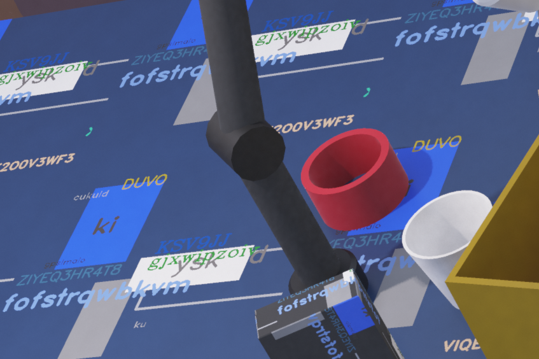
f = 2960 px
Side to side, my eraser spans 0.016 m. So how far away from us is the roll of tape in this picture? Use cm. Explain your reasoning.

True size ~ 9.0 cm
Endpoints: (314, 203), (396, 155)
Size in the image = sqrt((396 - 314)**2 + (203 - 155)**2) = 95 px
Depth = focal length * true size / size in the image = 2960 * 9.0 / 95 = 280.4 cm
